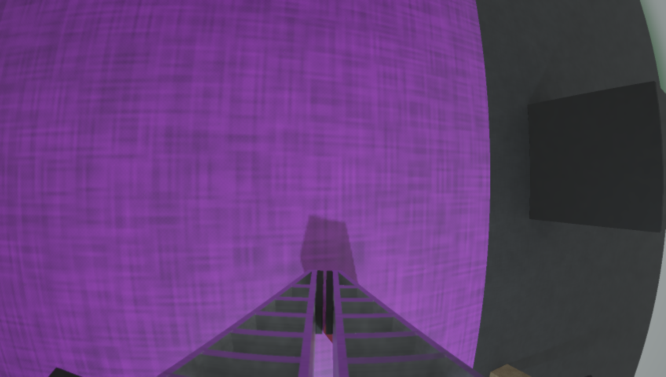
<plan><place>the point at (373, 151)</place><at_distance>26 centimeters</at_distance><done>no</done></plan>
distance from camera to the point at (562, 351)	151 centimeters
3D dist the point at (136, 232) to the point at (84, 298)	6 centimeters
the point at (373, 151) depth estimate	24 centimeters
